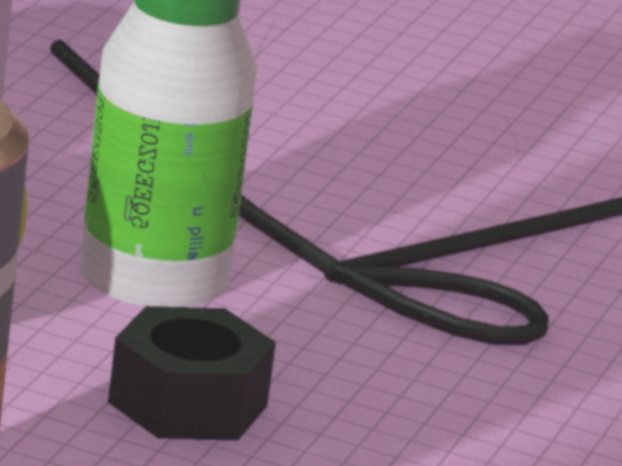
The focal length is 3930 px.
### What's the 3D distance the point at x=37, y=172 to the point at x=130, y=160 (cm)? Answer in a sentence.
I get 9.4 cm.

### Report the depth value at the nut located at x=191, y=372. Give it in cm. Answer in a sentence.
That's 104.5 cm.

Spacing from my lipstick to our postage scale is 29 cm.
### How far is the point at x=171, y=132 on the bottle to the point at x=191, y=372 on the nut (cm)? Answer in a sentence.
I get 8.4 cm.

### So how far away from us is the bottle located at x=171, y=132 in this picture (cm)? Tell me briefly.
About 109.8 cm from the camera.

